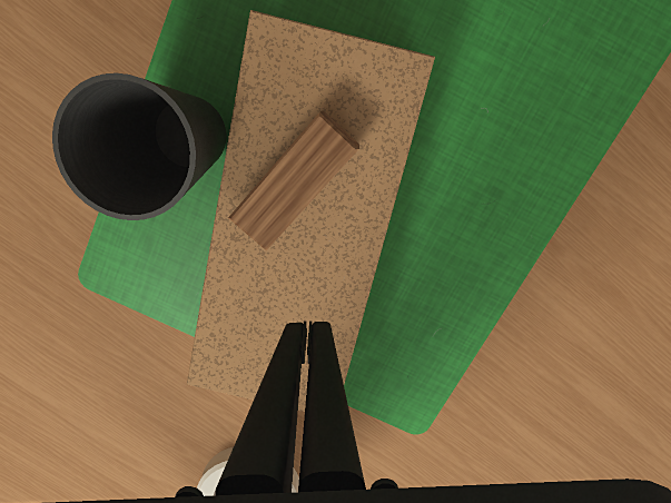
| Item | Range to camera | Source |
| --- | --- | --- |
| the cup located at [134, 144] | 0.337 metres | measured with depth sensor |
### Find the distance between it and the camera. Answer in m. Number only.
0.337

